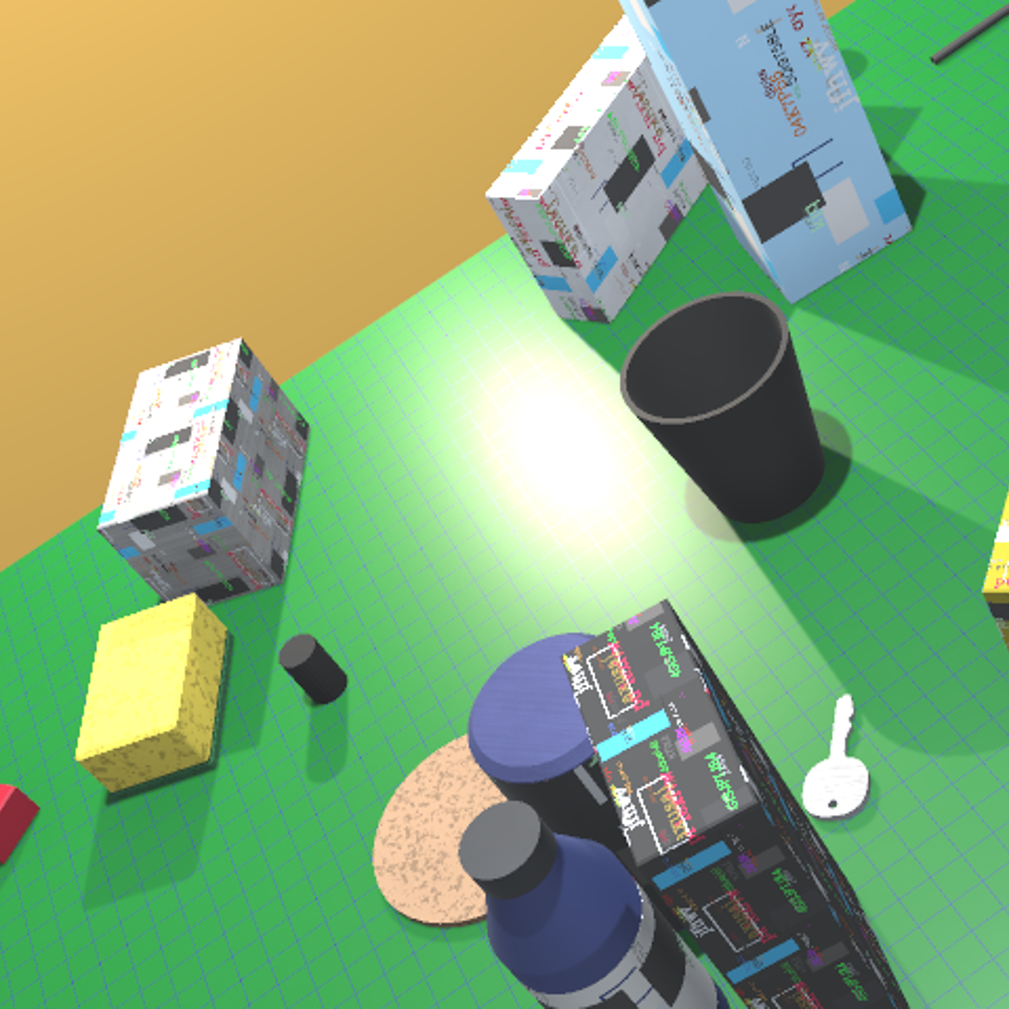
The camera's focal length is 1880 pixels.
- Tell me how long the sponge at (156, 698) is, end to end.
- around 3.7 in
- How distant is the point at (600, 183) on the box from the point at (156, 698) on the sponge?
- around 13.7 in
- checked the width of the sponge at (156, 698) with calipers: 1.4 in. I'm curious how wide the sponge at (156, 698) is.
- 1.4 in
